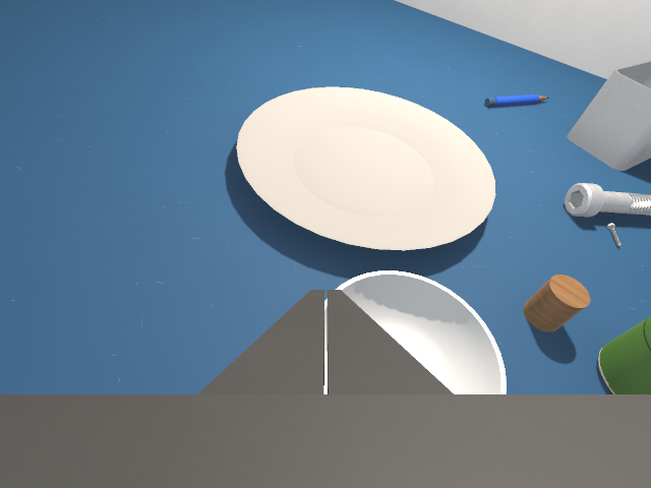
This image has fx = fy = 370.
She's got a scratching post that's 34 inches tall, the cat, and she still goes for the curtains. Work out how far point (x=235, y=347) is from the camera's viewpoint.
8.8 inches.
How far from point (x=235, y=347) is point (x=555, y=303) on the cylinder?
8.2 inches or so.
